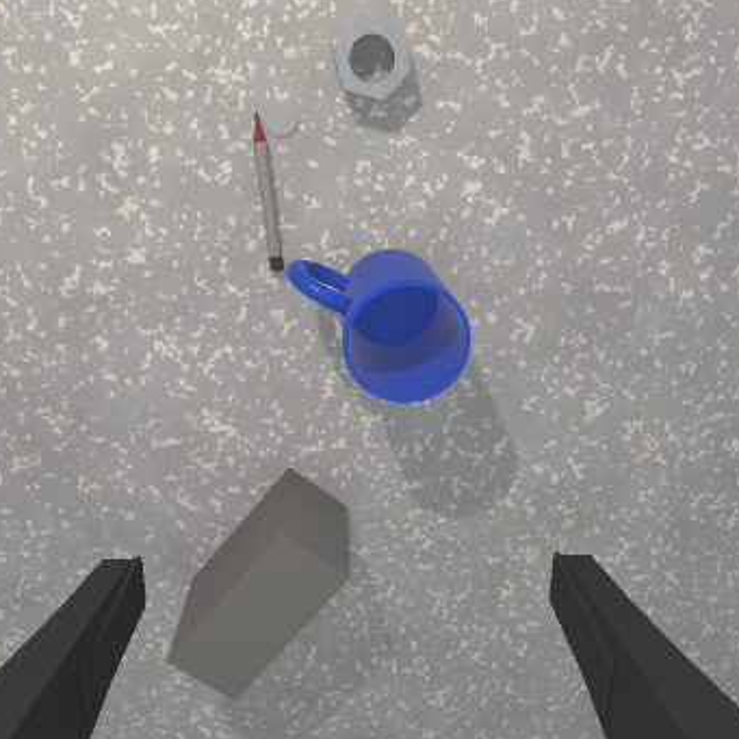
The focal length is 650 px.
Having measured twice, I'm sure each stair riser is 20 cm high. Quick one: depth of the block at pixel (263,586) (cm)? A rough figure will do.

39 cm.

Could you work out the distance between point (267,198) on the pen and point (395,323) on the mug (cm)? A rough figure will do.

11 cm.

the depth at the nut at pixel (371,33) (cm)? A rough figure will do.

35 cm.

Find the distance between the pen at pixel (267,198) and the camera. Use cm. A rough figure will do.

38 cm.

